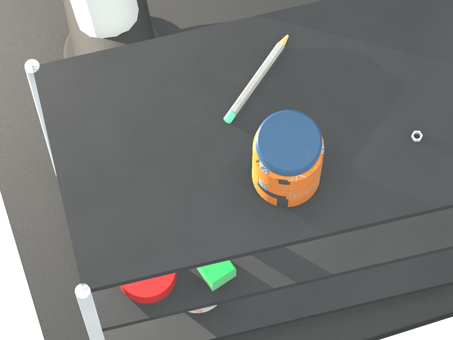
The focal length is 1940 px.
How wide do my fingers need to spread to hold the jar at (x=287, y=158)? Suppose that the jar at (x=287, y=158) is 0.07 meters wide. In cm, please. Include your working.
True size = 7.0 cm (as stated)
There's nothing to calculate: the width is 7.0 cm.
